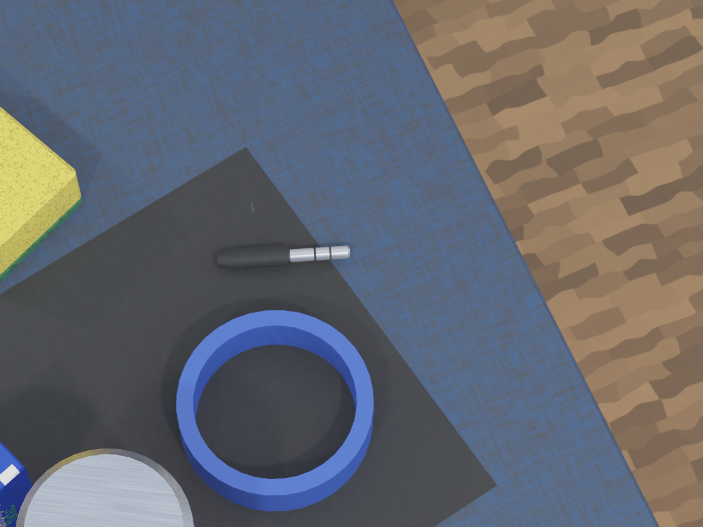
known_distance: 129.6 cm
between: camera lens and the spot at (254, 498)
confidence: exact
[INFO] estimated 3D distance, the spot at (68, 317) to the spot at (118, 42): 19.1 cm
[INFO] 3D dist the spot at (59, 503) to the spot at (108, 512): 2.6 cm
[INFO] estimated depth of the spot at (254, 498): 129.6 cm
